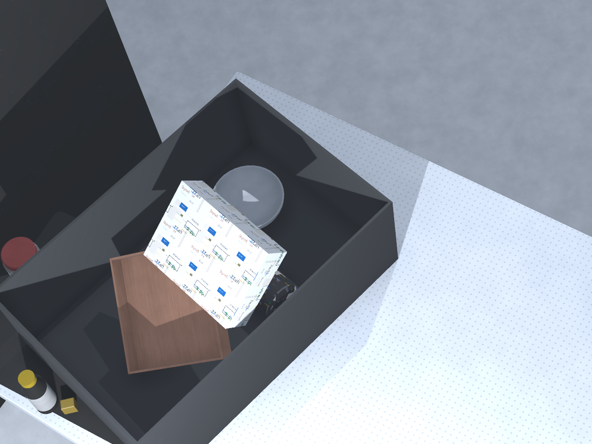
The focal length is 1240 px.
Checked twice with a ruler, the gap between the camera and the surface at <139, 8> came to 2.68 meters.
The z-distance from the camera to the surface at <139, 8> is 2.68 meters.
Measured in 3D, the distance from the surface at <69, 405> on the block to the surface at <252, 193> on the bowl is 0.4 meters.
